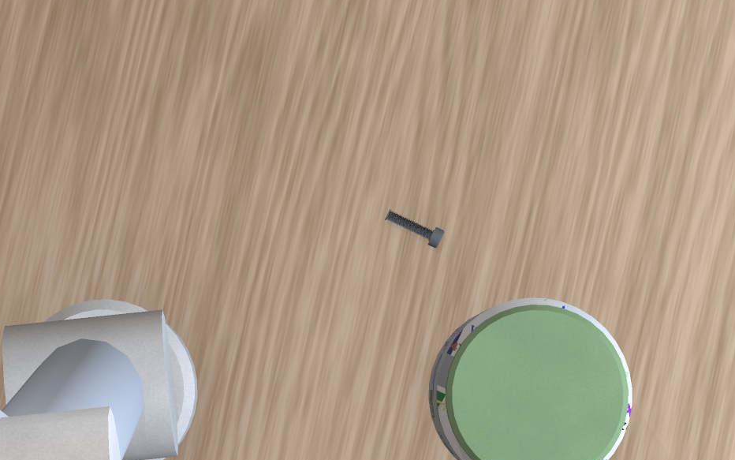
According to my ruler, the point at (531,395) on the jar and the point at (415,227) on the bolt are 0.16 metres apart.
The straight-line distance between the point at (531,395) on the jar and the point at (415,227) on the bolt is 0.16 metres.
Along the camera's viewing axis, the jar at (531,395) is 1.29 metres out.
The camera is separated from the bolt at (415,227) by 1.44 metres.
